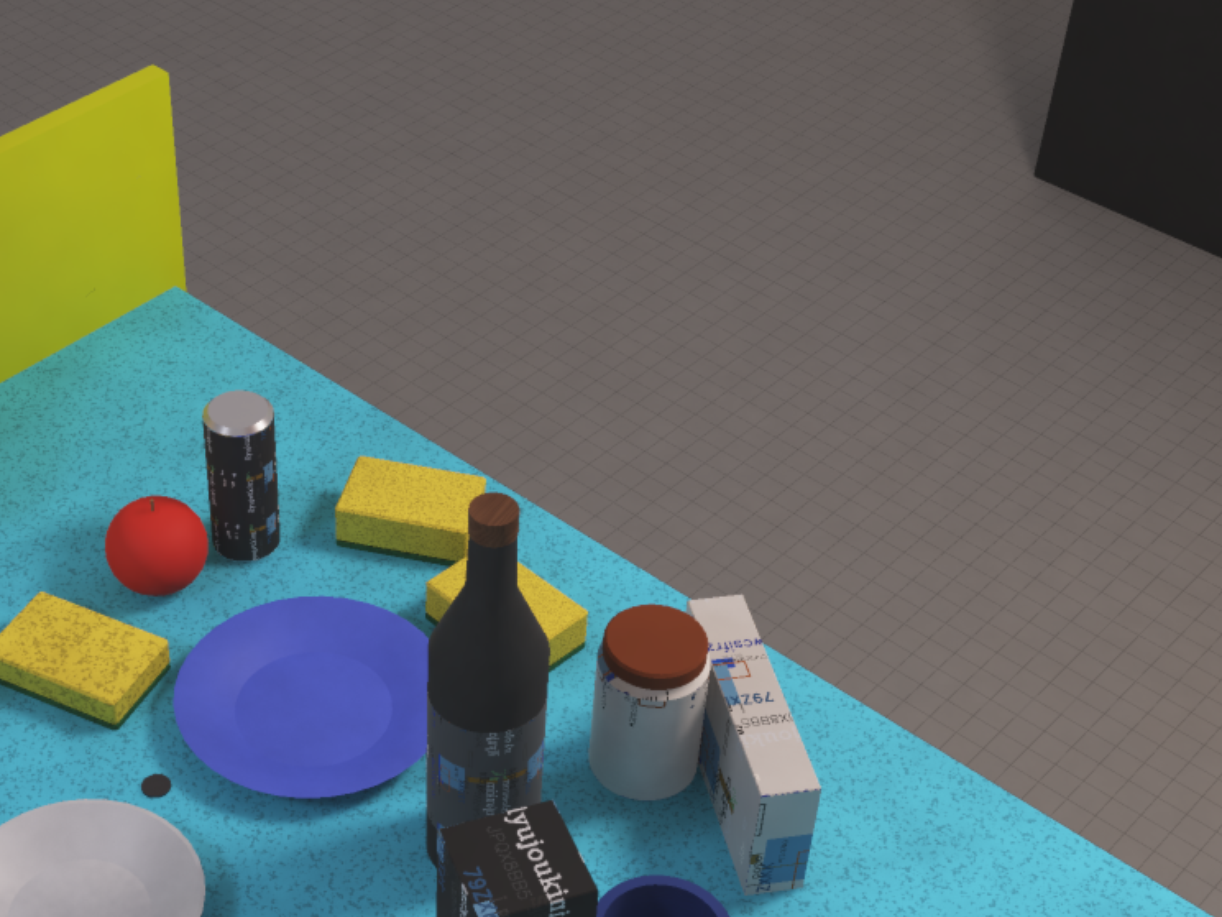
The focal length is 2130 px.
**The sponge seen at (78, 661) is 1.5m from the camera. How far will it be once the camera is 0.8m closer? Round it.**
0.7m

